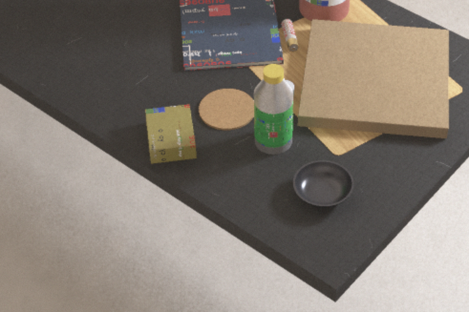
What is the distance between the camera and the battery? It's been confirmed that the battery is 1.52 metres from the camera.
1.52 metres.

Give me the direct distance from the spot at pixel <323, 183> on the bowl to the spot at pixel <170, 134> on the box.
About 0.2 metres.

